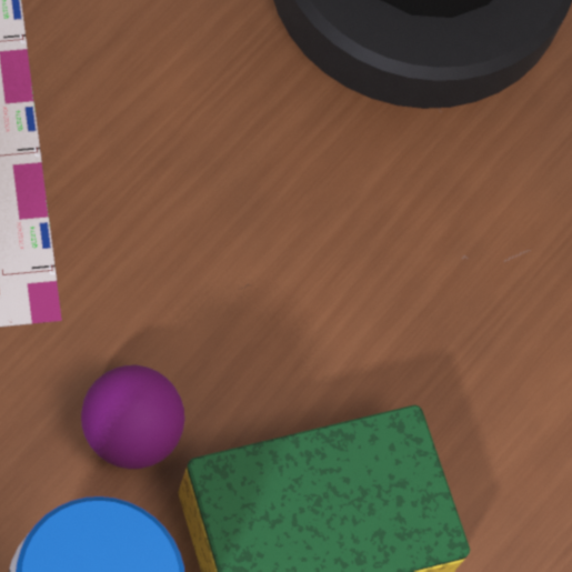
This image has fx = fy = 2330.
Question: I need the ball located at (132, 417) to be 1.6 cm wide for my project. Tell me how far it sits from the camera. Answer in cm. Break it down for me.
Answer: Real size ≈ 3.9 cm
Edge pixels: (81, 417), (183, 417)
Size in the image = 183 − 81 = 102 px
Depth = focal length × real size / size in the image = 2330 × 3.9 / 102 = 89.1 cm
